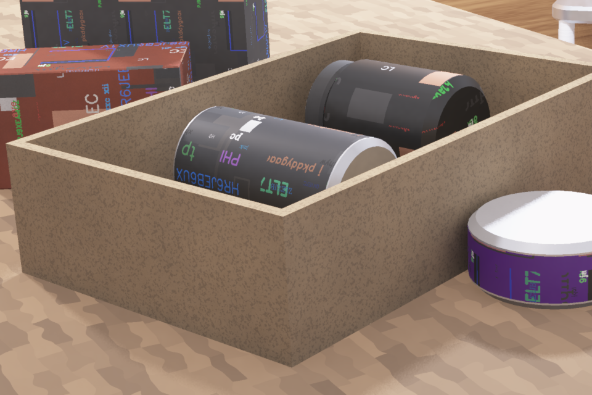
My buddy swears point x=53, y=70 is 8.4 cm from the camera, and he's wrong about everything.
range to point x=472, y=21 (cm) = 130
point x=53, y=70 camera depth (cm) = 90
